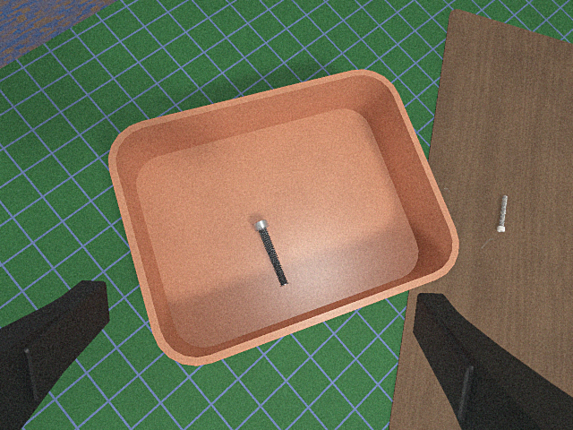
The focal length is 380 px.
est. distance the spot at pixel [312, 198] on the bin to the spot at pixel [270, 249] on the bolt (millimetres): 59
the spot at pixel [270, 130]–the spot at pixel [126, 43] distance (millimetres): 150
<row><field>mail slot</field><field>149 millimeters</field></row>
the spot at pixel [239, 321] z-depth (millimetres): 296
